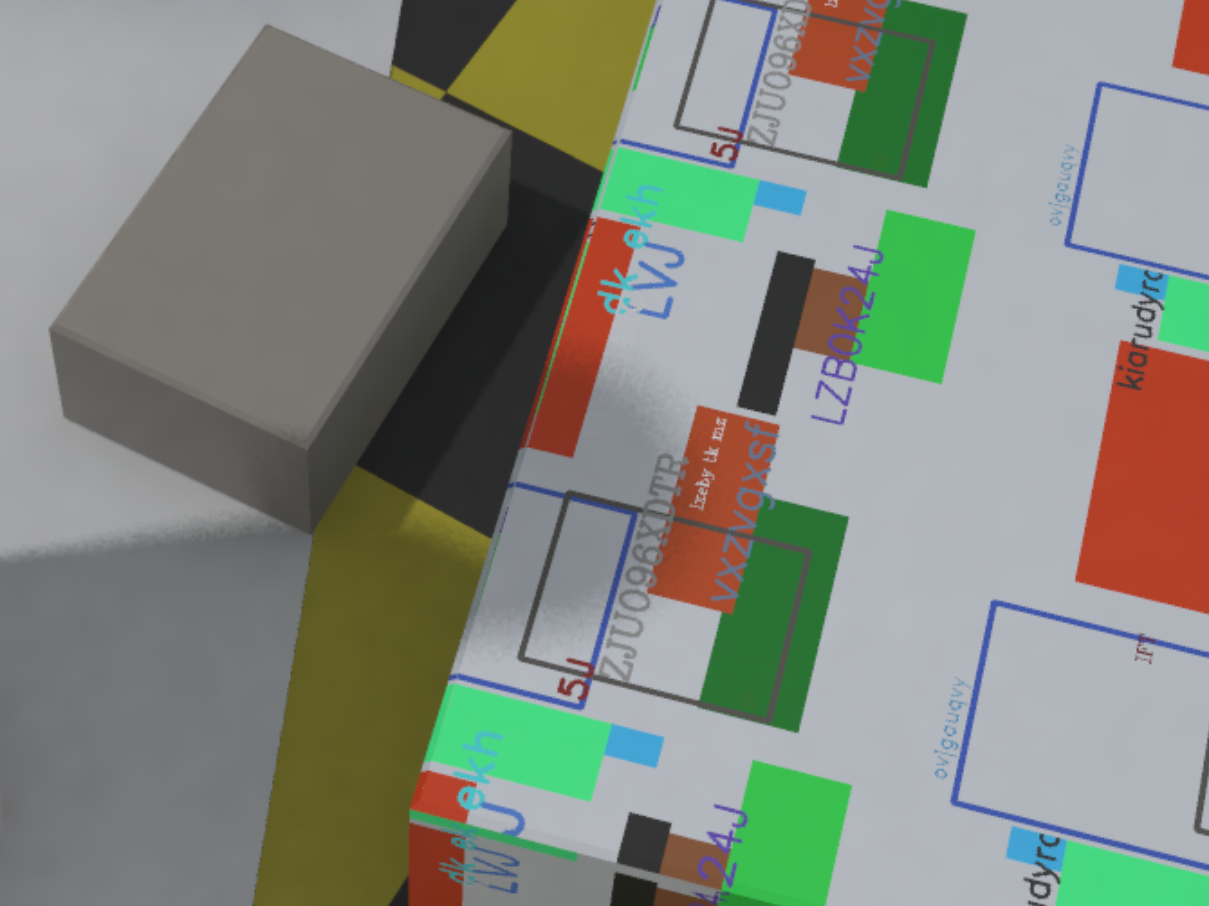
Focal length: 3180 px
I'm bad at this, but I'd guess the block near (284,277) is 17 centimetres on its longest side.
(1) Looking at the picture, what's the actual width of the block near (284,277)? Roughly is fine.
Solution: 4 centimetres.
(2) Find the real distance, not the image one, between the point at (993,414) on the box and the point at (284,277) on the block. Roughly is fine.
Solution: 9 centimetres.
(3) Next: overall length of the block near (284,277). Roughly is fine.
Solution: 6 centimetres.
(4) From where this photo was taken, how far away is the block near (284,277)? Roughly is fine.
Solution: 38 centimetres.
